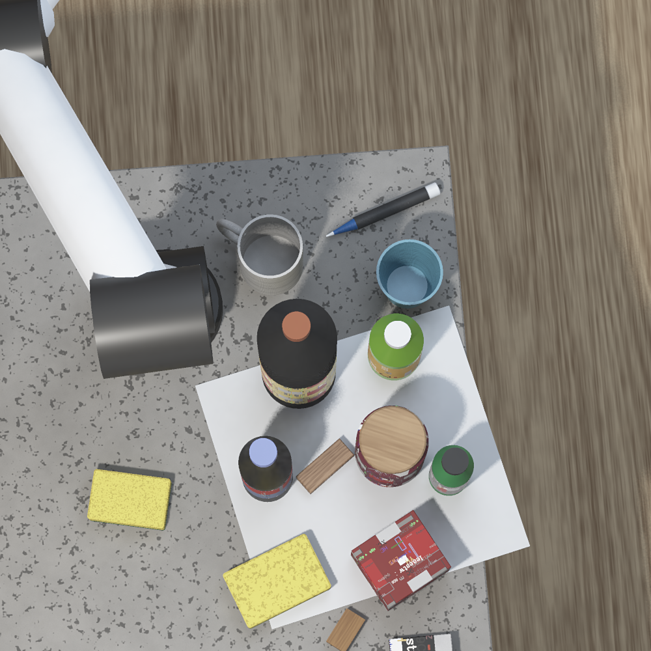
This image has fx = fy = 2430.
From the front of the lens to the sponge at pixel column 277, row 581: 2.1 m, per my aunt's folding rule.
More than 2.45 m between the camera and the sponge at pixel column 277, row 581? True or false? False.
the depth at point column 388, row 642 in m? 2.11
